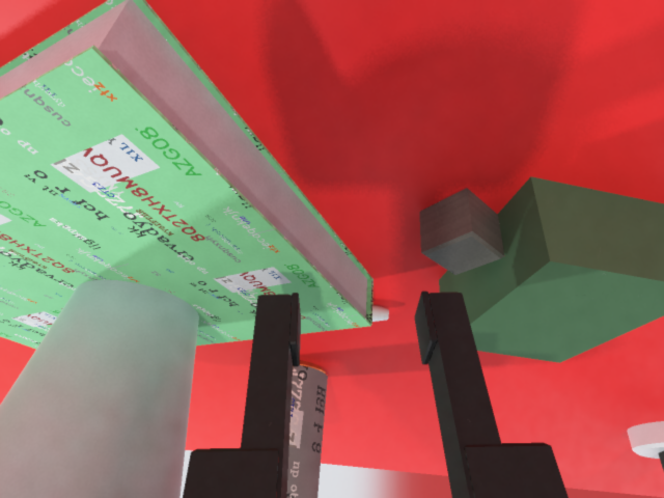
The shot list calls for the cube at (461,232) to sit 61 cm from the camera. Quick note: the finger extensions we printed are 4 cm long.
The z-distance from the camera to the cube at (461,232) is 13 cm.
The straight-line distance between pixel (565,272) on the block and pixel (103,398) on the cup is 15 cm.
